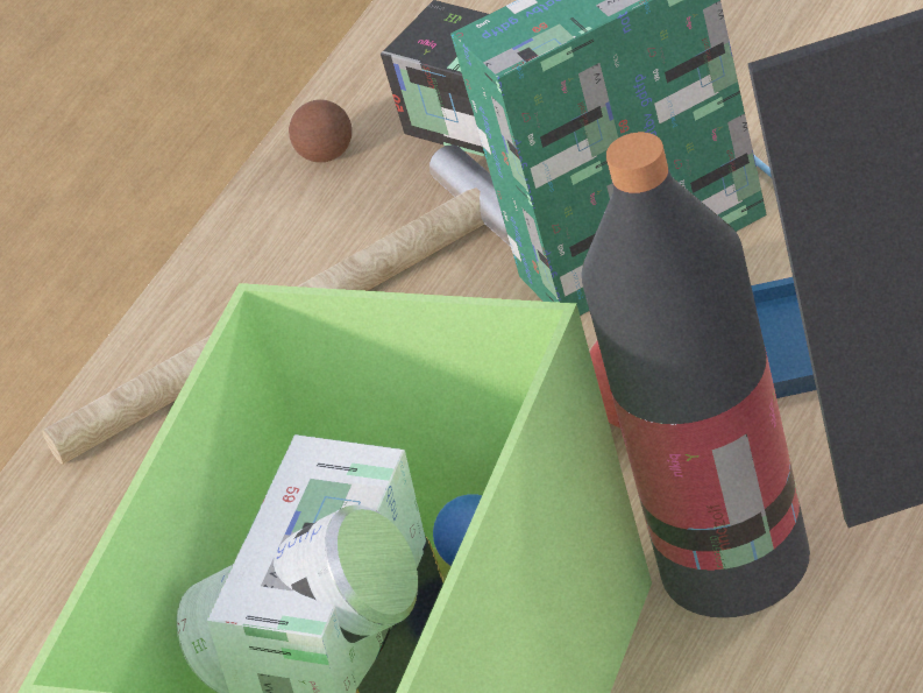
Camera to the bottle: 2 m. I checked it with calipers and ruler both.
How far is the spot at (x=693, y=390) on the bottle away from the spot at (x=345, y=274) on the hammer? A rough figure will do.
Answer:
roughly 0.5 m
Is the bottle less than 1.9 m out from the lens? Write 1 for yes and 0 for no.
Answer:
0
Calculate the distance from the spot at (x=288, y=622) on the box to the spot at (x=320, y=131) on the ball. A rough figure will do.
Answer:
roughly 0.7 m
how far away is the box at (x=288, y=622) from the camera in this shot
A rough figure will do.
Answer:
roughly 1.9 m
